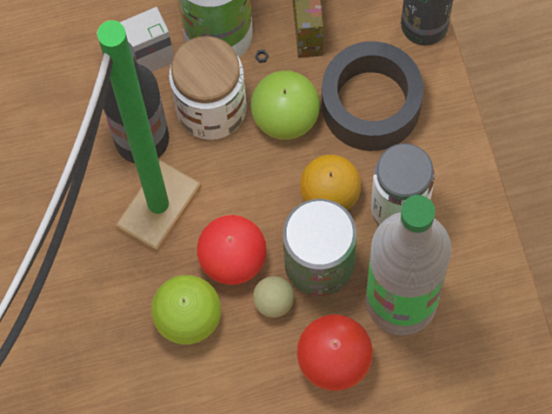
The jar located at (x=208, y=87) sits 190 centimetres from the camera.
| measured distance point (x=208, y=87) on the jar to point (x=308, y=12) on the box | 16 centimetres |
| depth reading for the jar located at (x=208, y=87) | 190 centimetres |
